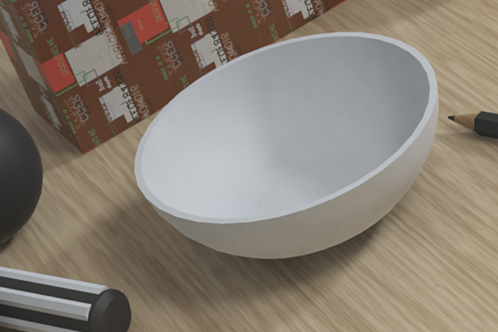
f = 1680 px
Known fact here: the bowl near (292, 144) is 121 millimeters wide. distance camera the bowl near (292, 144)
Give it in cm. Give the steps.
Physical size = 12.1 cm (from the question)
Opposite edges: (151, 203), (437, 92)
Size in pixels = √((437 - 151)² + (203 - 92)²) = 307 px
Distance = focal length × physical size / size in pixels = 1680 × 12.1 / 307 = 66.2 cm
